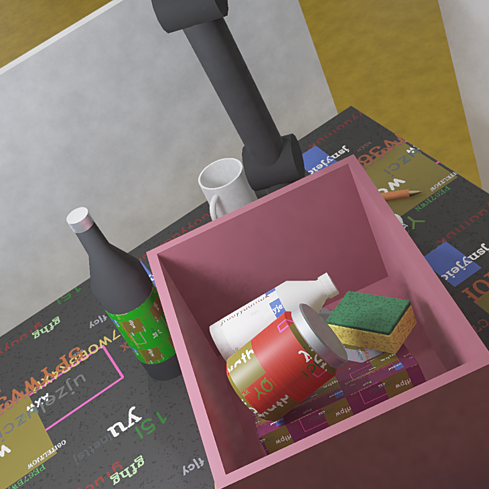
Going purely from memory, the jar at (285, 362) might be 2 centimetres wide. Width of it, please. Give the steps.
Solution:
Distance from the camera ≈ 98.8 cm
Endpoints: (260, 332), (310, 394)
Apparent size = √((310 - 260)² + (394 - 332)²) = 80 px
Focal length ≈ 920 px
True size = distance from the camera × apparent size / focal length = 98.8 × 80 / 920 = 8.6 cm
